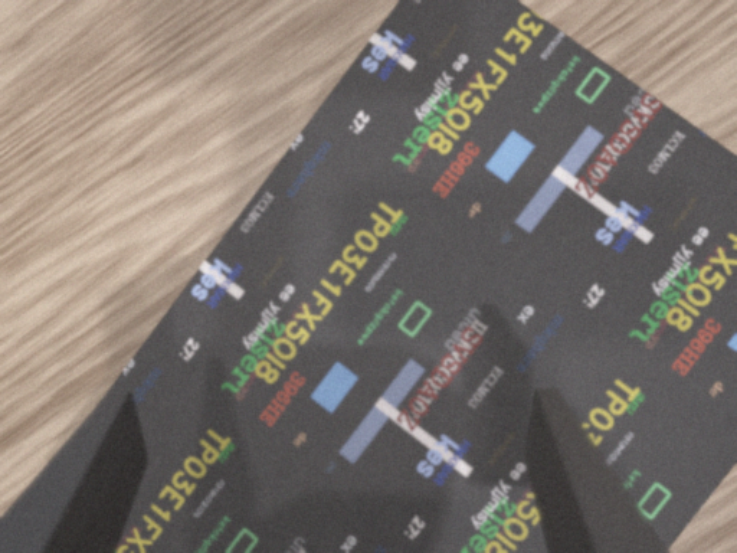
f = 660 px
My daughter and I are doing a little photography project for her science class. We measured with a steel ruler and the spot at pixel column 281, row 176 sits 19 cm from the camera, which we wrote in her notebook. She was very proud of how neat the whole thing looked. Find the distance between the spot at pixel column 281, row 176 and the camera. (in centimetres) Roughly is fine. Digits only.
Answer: 19
